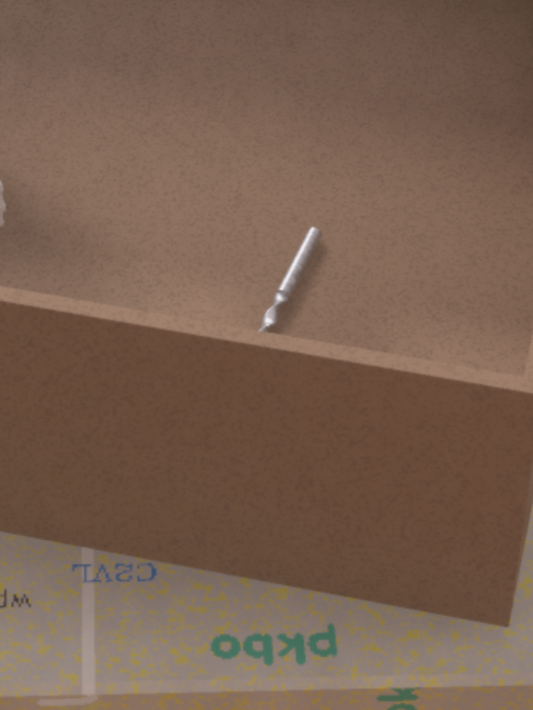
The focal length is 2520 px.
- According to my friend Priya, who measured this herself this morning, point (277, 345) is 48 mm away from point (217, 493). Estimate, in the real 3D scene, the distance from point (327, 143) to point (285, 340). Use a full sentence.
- The segment joining point (327, 143) and point (285, 340) has a length of 173 mm.
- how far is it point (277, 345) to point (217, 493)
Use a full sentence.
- From point (277, 345) to point (217, 493) it is 48 mm.
